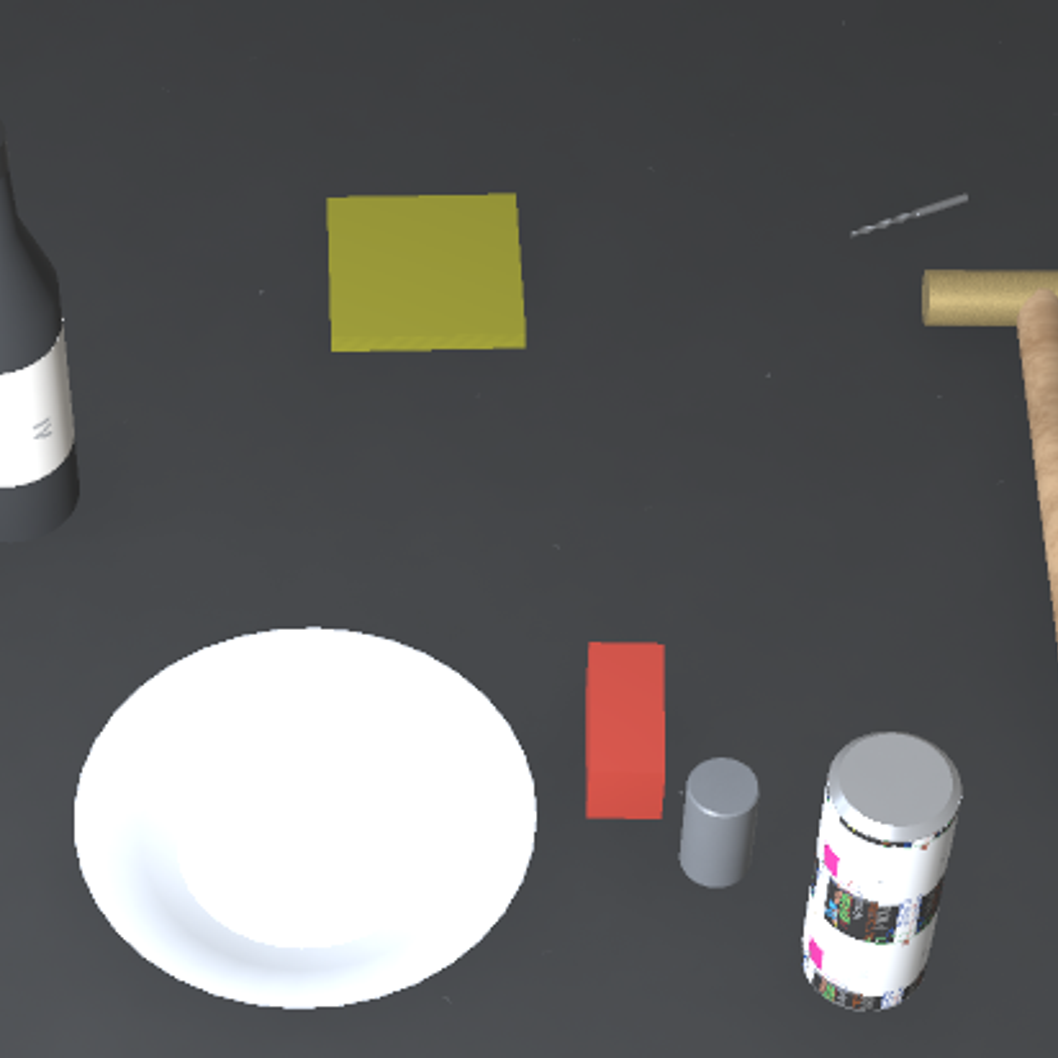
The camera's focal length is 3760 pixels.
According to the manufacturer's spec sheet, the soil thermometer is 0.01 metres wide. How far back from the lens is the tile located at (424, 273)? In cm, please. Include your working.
Physical size: about 9.1 cm
Opposite edges: (328, 274), (518, 270)
Size in pixels = sqrt((518 - 328)^2 + (274 - 270)^2) = 190 px
Distance = focal length * physical size / size in pixels = 3760 * 9.1 / 190 = 180.1 cm
